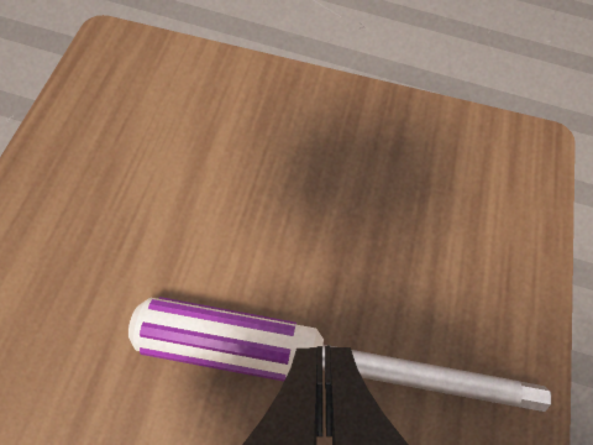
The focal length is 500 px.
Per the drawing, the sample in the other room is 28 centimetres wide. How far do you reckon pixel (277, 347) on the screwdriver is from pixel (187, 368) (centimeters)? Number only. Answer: 4
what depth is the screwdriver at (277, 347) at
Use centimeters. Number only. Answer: 16
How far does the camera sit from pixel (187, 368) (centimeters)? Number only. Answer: 17
